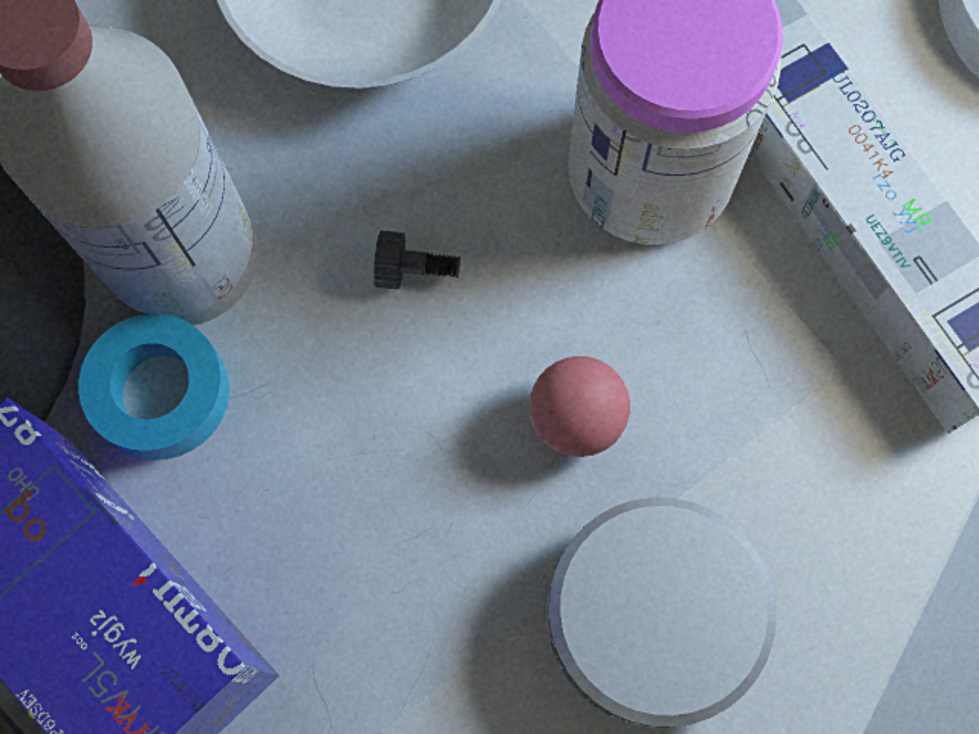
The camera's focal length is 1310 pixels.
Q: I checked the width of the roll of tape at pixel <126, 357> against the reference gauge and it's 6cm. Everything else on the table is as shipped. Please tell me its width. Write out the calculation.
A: True span = 6.0 cm (given)
Answer: 6.0 cm
